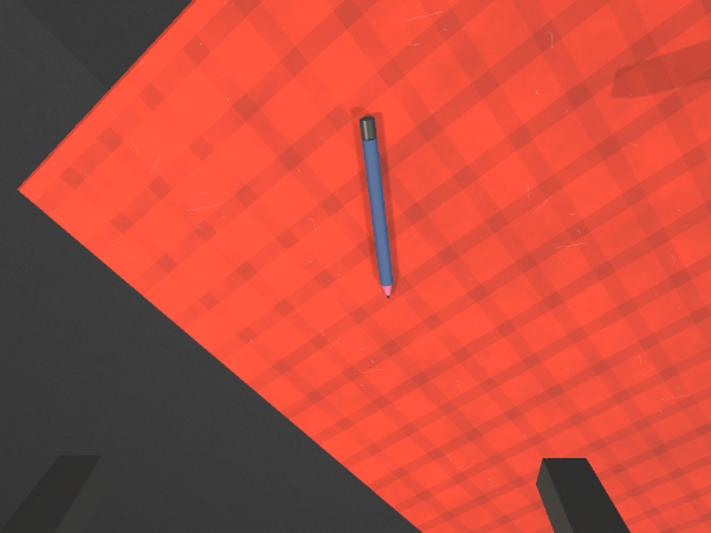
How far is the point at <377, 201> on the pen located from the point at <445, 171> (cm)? About 4.9 cm apart.
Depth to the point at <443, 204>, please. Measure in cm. The point at <443, 204> sits about 31.1 cm away.
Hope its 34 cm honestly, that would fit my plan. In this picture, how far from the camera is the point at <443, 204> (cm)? Roughly 31.1 cm.
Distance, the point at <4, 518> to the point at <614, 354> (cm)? approx 246.8 cm
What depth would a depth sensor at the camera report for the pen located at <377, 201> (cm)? 30 cm.
